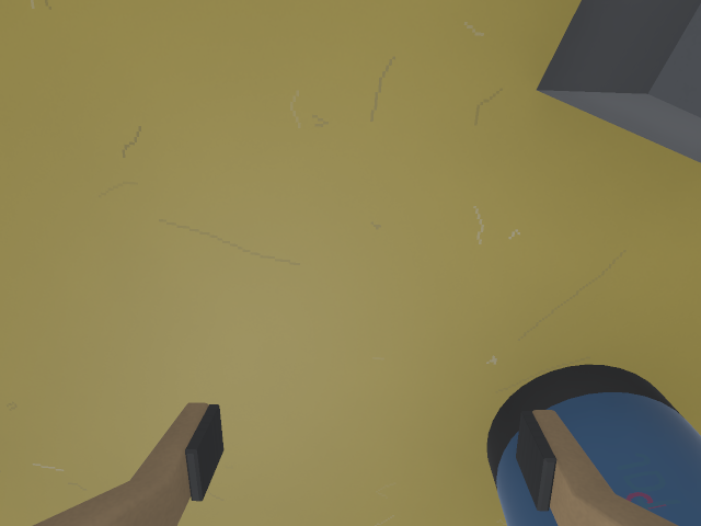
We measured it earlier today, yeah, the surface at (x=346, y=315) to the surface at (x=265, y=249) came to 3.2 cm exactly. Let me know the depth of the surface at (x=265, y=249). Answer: The depth is 14.7 cm.
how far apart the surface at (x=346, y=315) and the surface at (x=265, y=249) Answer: Straight line: 3.2 cm.
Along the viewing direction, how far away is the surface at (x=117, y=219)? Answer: It's 14.7 cm away.
